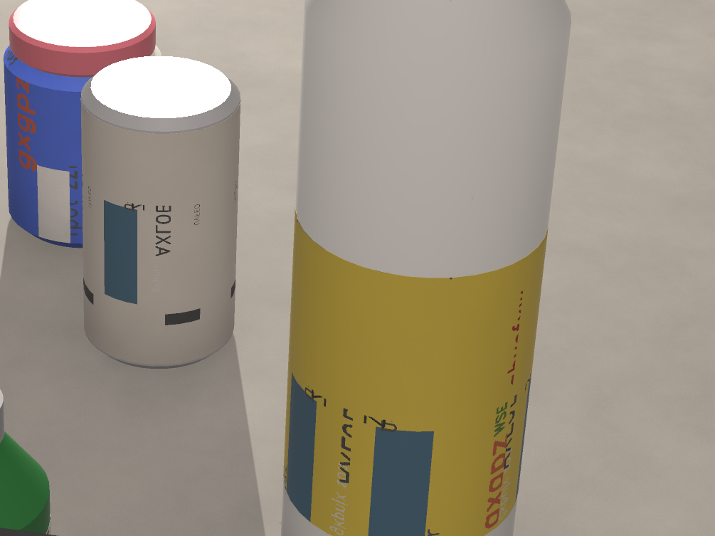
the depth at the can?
86.2 cm

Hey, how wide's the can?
6.5 cm

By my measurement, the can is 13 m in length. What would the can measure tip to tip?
Roughly 13.4 cm. The 13 m figure must have the wrong number or unit.

